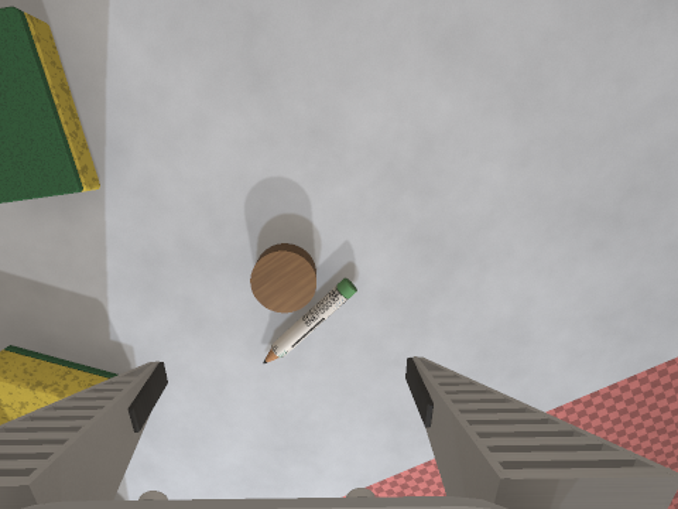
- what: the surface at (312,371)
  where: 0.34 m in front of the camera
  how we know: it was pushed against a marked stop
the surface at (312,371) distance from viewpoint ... 0.34 m
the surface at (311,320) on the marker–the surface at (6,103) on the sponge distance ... 0.296 m
